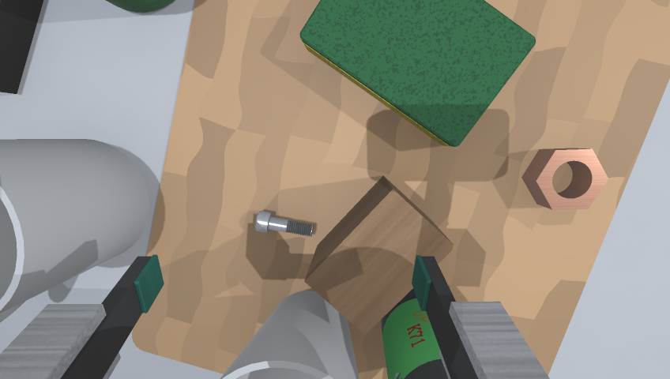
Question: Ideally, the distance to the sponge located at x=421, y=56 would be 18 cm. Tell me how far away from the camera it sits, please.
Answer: It's 17.4 cm away.

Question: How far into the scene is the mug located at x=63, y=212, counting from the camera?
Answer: It's 15.7 cm away.

